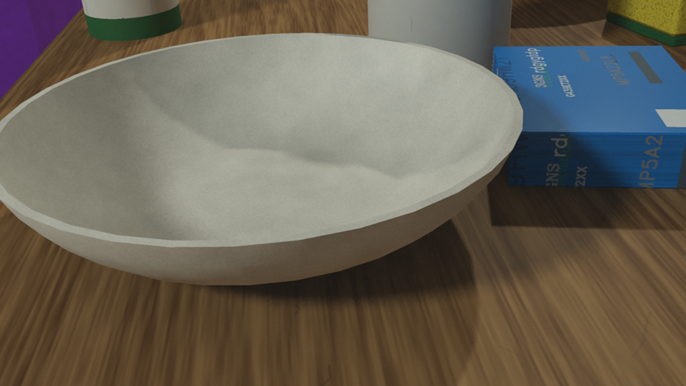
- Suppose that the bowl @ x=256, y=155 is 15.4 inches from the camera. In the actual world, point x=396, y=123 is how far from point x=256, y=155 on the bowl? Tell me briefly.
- Straight line: 3.1 inches.
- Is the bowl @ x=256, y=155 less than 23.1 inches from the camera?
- Yes.
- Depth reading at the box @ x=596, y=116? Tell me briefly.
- It's 14 inches away.
